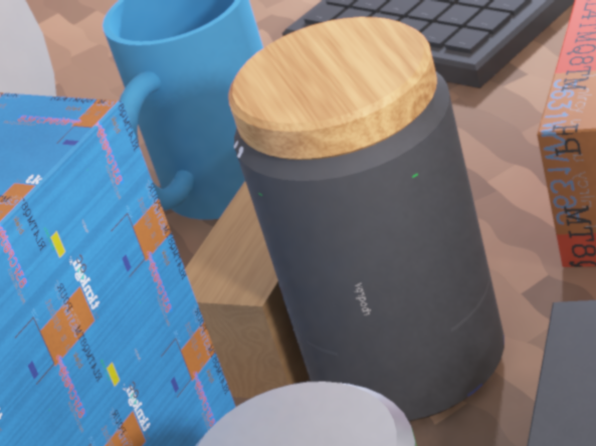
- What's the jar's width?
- 76 mm
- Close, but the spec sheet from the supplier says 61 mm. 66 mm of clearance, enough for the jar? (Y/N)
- Y
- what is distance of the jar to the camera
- 448 mm
